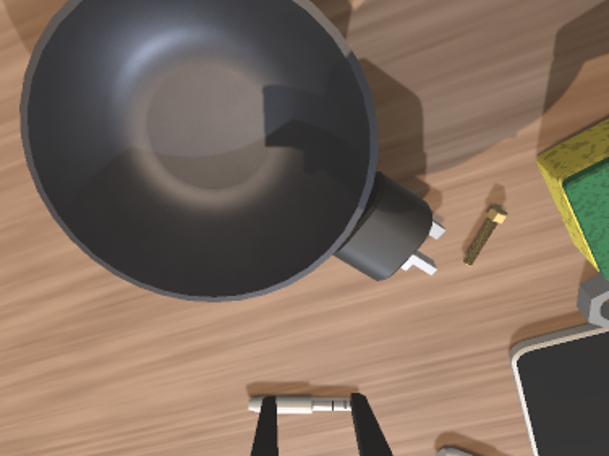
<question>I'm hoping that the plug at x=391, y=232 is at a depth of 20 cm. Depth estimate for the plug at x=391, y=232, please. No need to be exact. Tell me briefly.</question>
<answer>It's 23 cm away.</answer>
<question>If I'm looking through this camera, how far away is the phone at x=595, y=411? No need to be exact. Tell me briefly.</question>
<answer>Its depth is about 32 cm.</answer>
